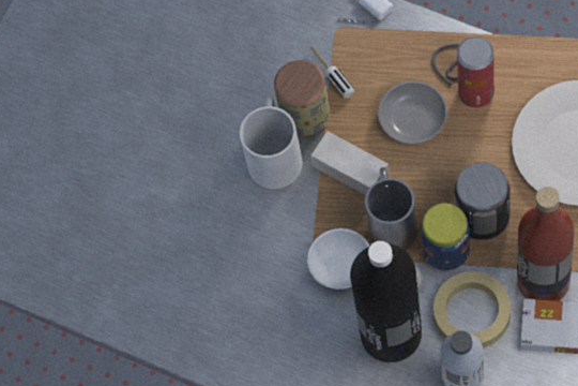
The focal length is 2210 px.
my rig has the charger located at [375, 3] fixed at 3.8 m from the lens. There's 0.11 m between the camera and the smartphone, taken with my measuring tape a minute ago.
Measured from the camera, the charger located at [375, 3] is 3.8 m away.
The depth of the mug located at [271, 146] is 3.73 m.
